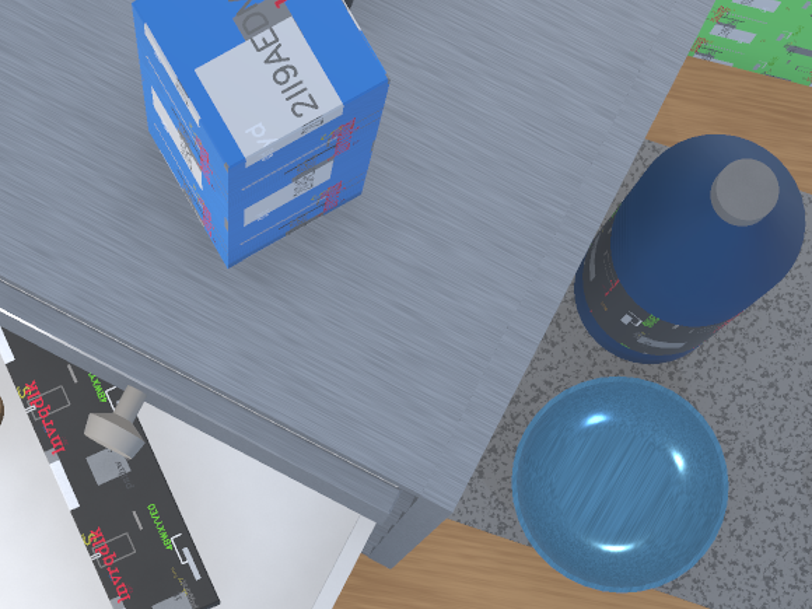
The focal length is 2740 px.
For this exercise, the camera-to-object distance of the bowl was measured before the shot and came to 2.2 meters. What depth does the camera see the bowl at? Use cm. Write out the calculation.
Depth = 220.0 cm (as stated)
So the depth is 220.0 cm.
